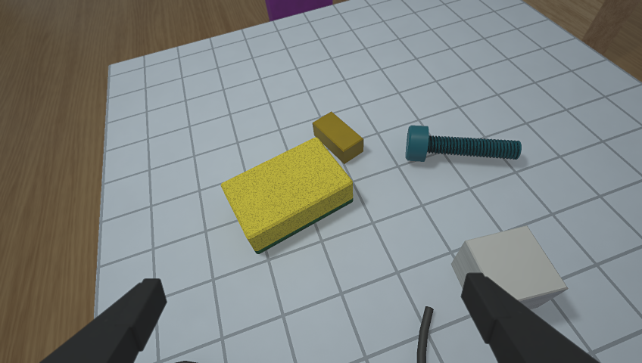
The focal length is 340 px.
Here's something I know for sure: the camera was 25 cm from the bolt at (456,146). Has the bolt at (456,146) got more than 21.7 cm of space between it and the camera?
Yes

